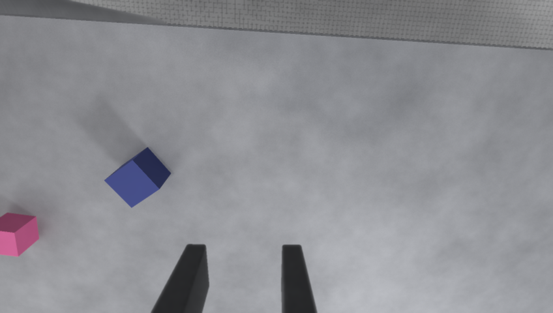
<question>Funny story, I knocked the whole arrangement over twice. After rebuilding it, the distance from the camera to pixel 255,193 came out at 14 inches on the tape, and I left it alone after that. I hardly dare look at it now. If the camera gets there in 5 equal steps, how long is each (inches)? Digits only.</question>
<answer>2.8</answer>
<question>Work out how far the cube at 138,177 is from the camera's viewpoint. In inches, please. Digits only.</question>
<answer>11.8</answer>
